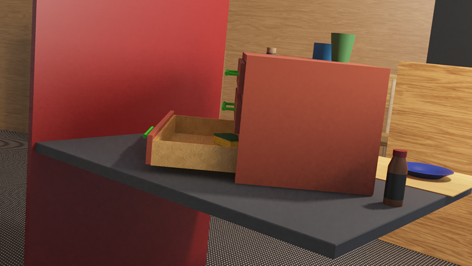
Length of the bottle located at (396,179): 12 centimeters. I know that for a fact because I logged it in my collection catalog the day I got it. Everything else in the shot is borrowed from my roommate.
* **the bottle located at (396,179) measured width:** 4 centimeters.
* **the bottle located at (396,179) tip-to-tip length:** 12 centimeters.
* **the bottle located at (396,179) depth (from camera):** 113.5 centimeters.
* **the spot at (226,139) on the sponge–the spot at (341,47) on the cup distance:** 39.3 centimeters.
